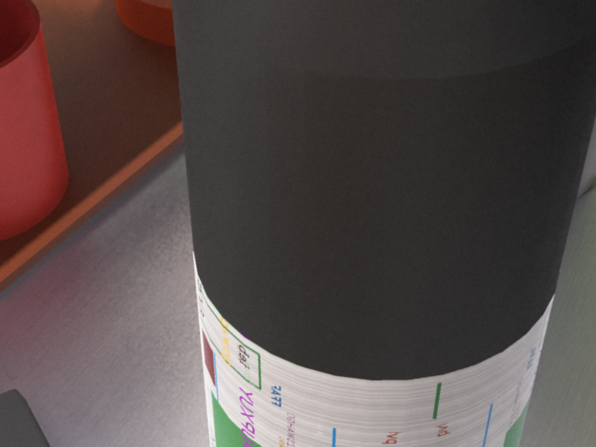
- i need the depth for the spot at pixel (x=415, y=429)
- About 0.24m.
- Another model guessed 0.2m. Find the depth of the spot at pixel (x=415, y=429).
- About 0.24m.
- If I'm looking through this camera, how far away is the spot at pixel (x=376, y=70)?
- About 0.176m.
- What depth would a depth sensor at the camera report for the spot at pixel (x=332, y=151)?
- About 0.189m.
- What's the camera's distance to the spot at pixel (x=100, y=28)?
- About 0.61m.
